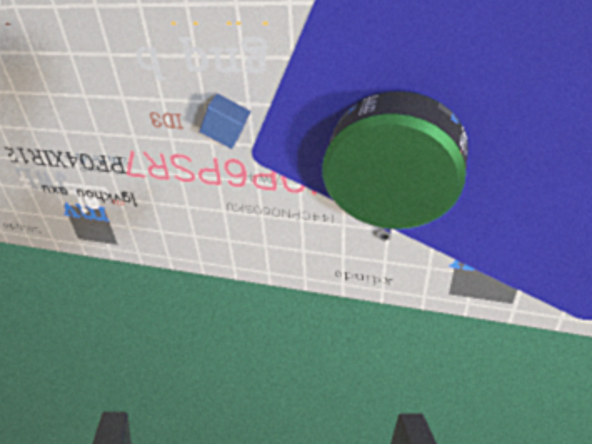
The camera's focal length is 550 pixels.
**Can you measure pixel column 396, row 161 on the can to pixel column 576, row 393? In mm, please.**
1842 mm

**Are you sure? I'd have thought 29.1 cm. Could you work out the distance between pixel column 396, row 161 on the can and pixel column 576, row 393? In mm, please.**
1842 mm

